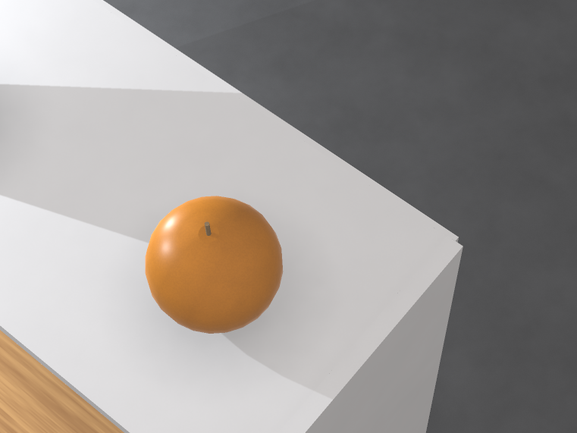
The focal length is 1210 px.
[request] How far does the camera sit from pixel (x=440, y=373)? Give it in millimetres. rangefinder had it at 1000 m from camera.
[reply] It looks closer to 1007 mm, so I'd double-check that 1000 m.
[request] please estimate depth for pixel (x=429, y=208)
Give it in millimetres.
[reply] It's 1086 mm away.
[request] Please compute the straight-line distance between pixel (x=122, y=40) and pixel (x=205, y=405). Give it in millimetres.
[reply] About 252 mm apart.
